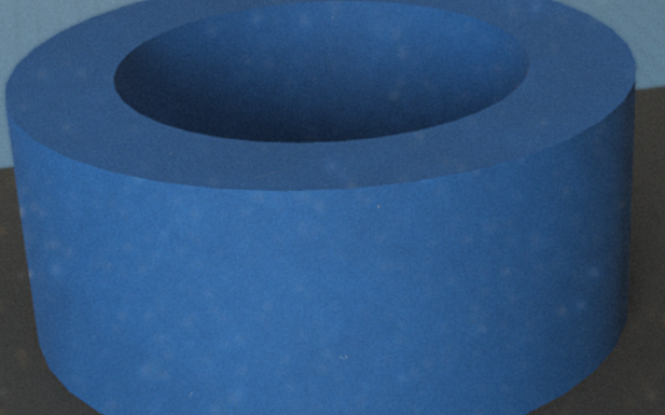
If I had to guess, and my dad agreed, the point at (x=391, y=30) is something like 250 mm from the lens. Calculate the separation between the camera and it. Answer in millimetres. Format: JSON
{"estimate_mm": 342}

